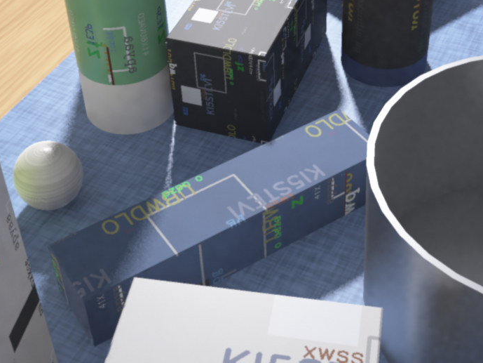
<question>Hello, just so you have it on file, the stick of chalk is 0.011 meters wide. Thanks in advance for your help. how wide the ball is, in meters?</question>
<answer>About 0.038 m</answer>
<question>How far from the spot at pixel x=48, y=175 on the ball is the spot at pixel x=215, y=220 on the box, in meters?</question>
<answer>About 0.103 m</answer>
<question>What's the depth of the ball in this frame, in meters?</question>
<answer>About 0.507 m</answer>
